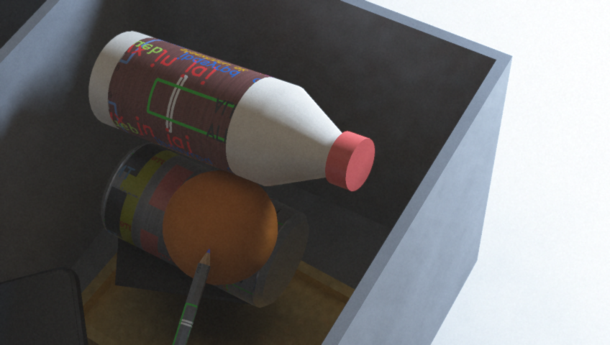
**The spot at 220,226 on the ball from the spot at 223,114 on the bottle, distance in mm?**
Approx. 62 mm

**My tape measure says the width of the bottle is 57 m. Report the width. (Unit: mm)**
I think there's been a mix-up: it looks like 57 mm, not 57 m.

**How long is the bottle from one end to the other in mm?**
Approx. 175 mm

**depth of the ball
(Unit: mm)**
Approx. 615 mm

